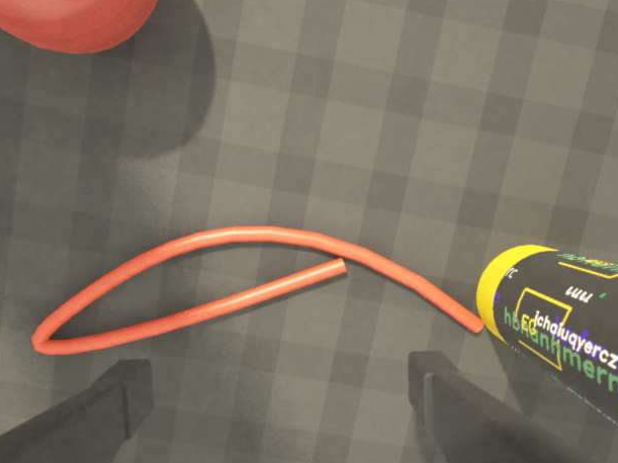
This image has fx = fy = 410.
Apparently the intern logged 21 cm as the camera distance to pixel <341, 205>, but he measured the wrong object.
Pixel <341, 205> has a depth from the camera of 18 cm.
